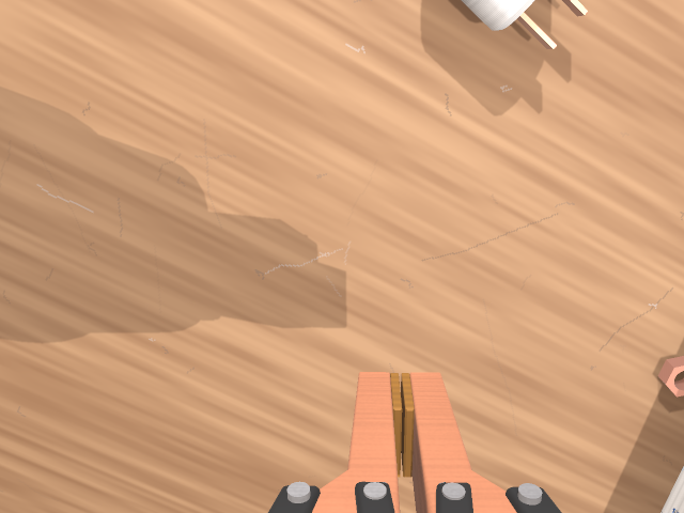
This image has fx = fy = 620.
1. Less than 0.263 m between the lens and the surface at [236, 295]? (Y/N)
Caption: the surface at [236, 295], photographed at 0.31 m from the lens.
N
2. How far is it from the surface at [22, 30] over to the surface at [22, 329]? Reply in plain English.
I get 0.144 m.
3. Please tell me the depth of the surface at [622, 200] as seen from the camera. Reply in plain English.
It's 0.29 m away.
